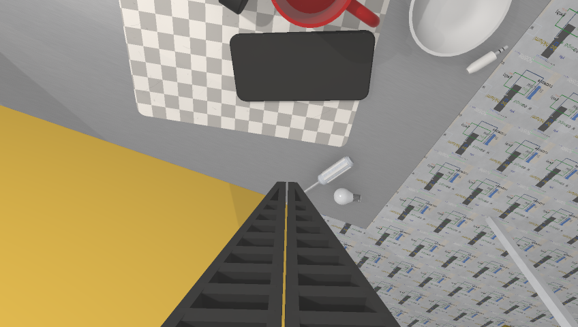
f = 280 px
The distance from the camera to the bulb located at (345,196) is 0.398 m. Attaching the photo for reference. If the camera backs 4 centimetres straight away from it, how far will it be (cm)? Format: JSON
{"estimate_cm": 43.8}
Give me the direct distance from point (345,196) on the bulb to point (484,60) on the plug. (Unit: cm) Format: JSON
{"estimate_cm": 22.4}
